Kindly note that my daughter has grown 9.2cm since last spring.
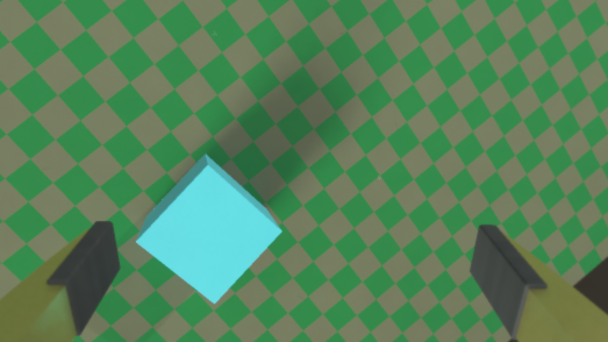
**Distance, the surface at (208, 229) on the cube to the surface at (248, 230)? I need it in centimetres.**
1.4cm

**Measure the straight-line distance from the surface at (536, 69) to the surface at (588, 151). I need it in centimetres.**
5.2cm

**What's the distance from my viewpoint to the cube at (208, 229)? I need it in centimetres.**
15.3cm

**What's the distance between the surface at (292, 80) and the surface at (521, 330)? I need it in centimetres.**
12.6cm

